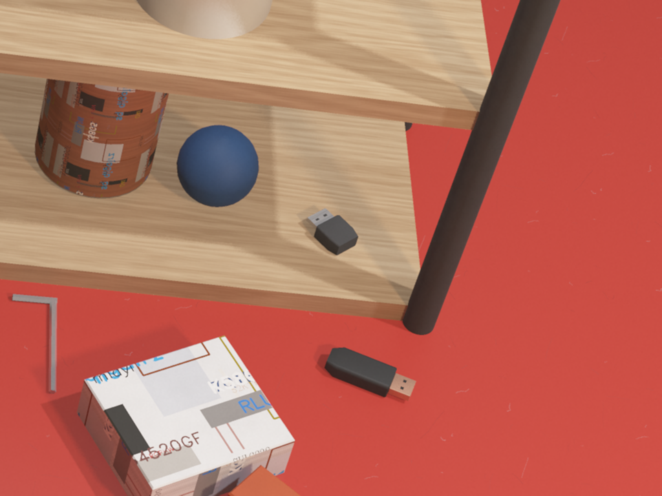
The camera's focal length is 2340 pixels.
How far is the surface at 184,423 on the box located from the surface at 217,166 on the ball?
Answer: 0.164 meters.
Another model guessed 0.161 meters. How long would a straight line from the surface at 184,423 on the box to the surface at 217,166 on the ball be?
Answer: 0.164 meters.
